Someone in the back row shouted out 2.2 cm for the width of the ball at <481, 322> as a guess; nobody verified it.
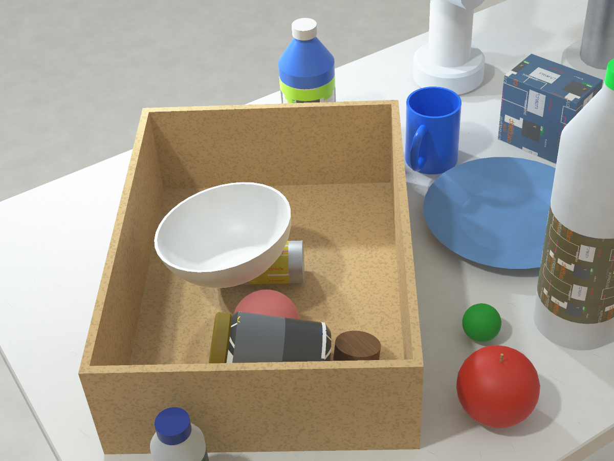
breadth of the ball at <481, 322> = 3.9 cm.
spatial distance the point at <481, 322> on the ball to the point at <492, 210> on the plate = 21.2 cm.
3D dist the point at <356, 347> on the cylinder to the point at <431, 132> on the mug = 33.1 cm.
